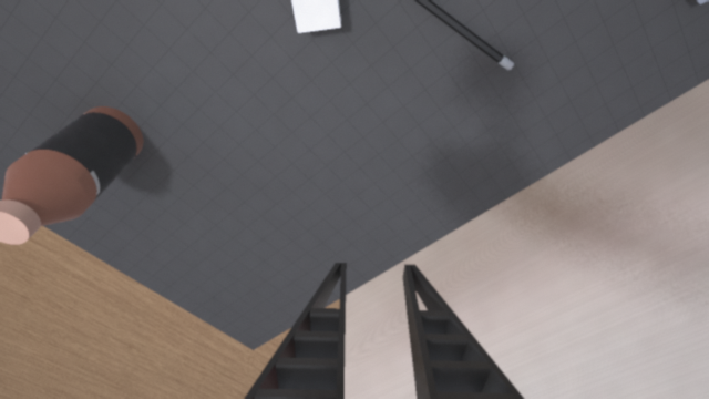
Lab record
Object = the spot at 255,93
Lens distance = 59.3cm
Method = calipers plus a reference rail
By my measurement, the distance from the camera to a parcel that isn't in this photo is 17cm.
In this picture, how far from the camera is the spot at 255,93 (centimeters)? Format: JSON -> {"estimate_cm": 59.3}
